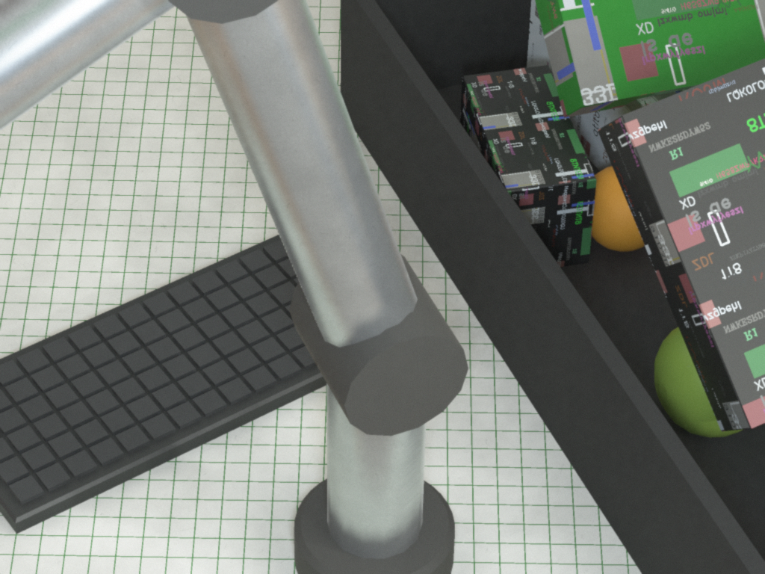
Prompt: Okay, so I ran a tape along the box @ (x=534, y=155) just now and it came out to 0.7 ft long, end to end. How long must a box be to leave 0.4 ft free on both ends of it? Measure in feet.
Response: That would be 1.5 ft.

